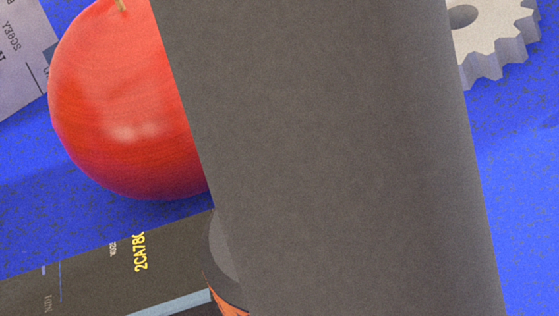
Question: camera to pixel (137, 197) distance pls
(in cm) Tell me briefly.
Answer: About 67cm from the camera.

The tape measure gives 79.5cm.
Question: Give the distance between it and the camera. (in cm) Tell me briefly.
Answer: That's given as 79.5cm.

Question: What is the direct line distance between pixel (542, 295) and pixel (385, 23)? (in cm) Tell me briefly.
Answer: I get 36.5cm.

